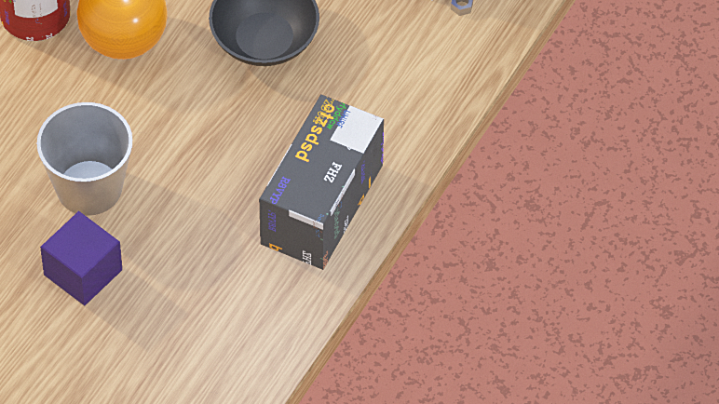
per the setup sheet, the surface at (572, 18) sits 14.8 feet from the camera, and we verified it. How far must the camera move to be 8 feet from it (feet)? 6.8 feet
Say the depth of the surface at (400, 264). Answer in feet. 14.1 feet
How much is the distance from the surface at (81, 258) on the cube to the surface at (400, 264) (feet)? 3.9 feet
